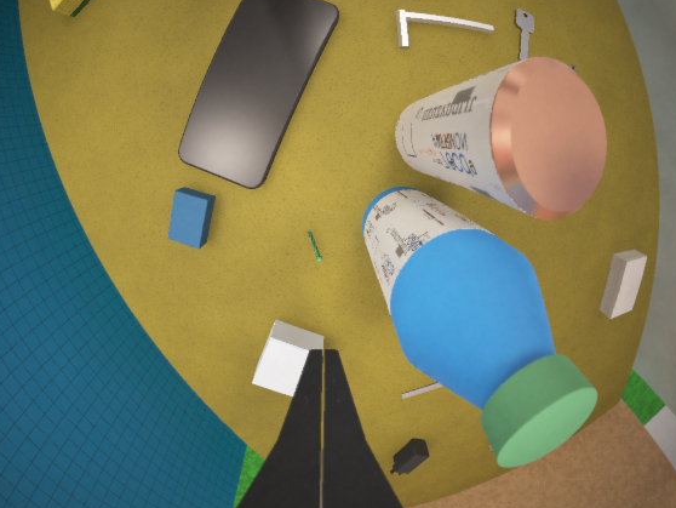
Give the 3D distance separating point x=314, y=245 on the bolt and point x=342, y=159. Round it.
About 6 cm.
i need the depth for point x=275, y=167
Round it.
Approximately 20 cm.
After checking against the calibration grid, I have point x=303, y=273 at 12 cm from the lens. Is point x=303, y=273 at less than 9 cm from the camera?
no
